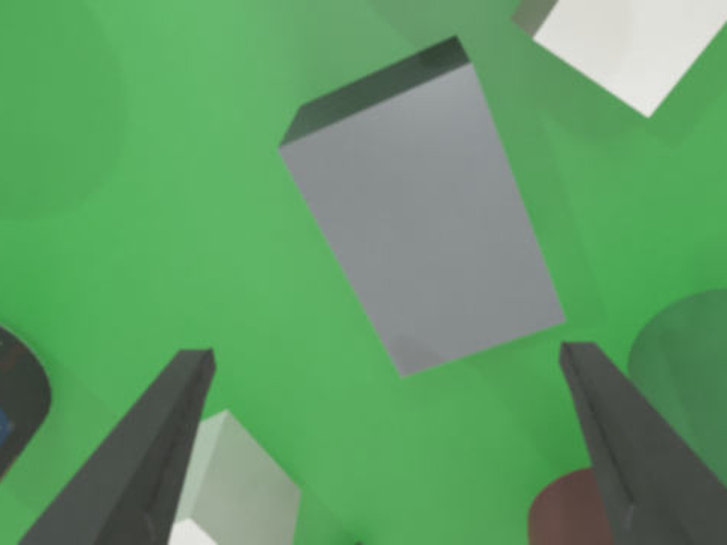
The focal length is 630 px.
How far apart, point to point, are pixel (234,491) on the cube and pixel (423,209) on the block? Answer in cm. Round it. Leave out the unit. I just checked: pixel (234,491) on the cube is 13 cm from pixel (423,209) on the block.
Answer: 13
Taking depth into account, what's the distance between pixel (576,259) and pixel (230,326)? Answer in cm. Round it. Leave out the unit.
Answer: 12
